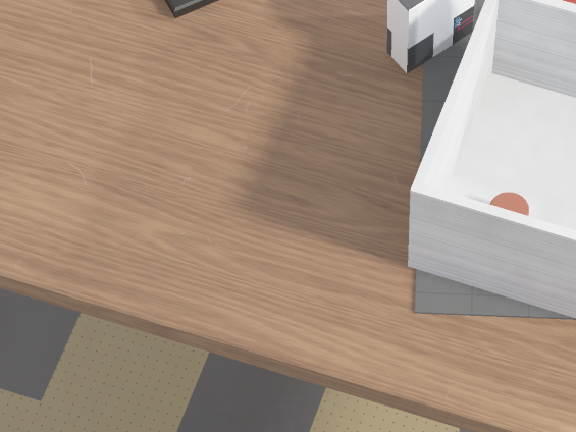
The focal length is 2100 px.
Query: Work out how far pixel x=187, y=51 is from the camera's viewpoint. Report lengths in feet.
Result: 5.7 feet, roughly.
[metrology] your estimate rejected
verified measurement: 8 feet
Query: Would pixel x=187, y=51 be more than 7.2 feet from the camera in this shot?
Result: yep
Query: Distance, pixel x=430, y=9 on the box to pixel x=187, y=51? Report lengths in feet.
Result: It comes to 1 foot.
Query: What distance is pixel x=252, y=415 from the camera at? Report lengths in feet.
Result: It's 10.7 feet away.
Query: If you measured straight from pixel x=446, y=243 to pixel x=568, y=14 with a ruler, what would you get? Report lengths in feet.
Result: I get 0.9 feet.
